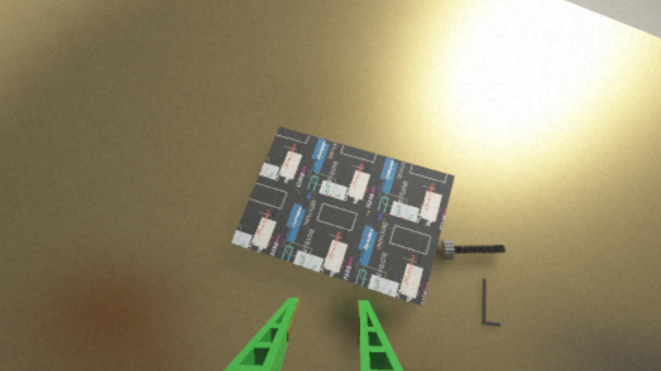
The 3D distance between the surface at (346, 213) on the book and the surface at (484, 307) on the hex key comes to 15.2 cm.
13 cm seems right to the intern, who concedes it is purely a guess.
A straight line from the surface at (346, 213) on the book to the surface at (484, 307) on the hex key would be 15.2 cm long.
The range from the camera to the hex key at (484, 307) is 29.3 cm.
